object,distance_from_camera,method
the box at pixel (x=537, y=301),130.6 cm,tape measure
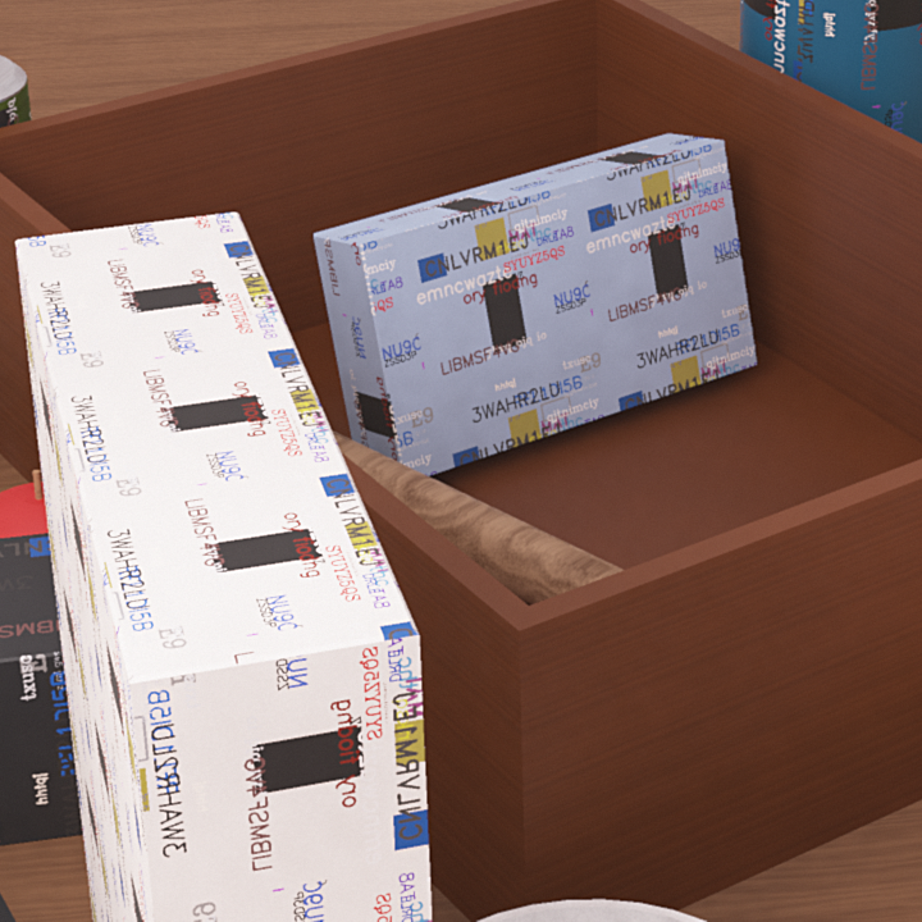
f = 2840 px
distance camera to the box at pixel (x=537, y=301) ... 130.6 cm
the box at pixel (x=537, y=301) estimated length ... 20.5 cm
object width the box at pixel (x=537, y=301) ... 11.9 cm
